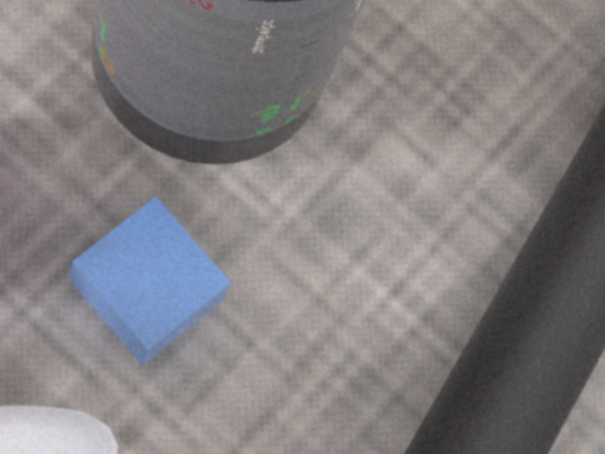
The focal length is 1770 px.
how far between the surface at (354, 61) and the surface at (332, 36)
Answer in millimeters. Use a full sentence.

Measured point to point, the surface at (354, 61) and the surface at (332, 36) are 63 mm apart.

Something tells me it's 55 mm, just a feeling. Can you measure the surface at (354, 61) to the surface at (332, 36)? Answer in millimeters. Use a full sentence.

The segment joining the surface at (354, 61) and the surface at (332, 36) has a length of 63 mm.

